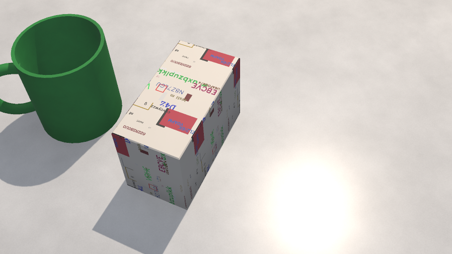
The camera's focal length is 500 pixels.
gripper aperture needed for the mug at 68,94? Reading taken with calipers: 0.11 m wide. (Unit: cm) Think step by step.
True size ~ 11.0 cm (given)
There's nothing to calculate: the width is 11.0 cm.
